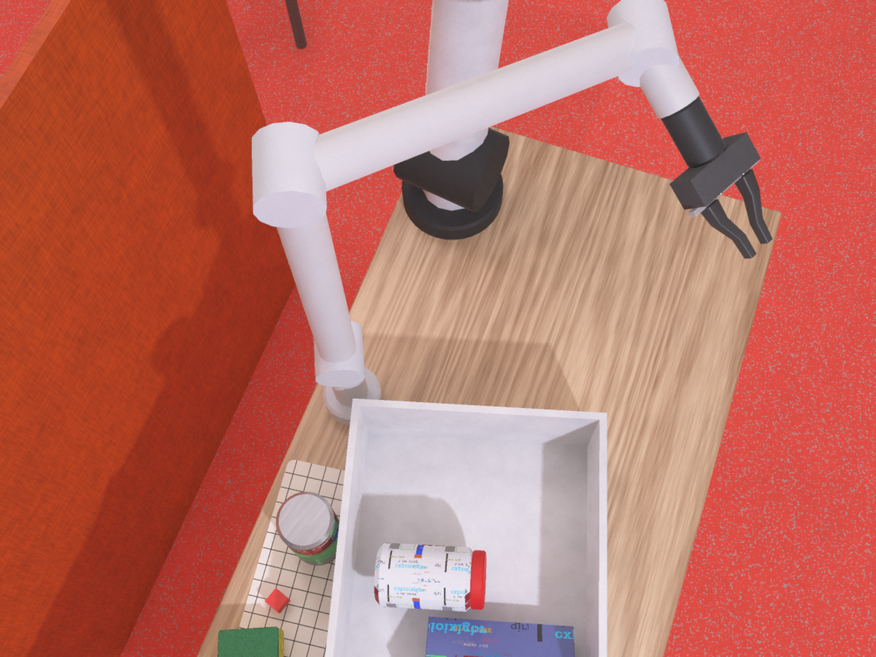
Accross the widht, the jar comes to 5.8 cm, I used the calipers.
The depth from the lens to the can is 88.2 cm.
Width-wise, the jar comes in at 5.8 cm.
